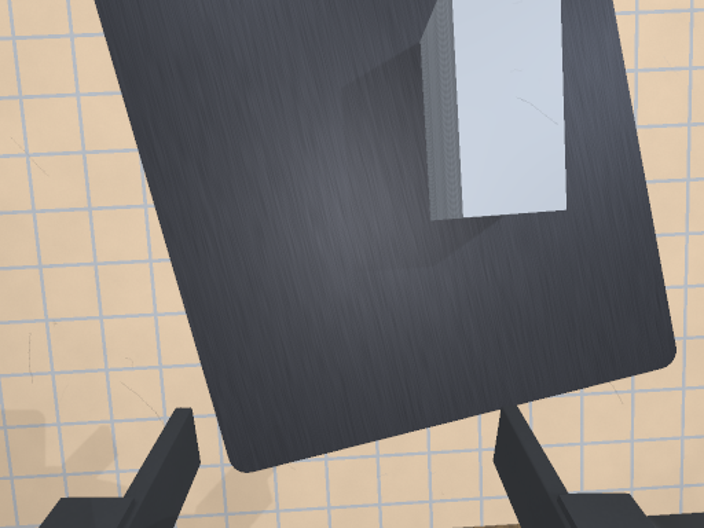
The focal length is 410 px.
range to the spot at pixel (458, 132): 16 centimetres
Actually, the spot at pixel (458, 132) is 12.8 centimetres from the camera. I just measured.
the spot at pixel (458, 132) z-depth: 12.8 centimetres
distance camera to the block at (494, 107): 12.7 centimetres
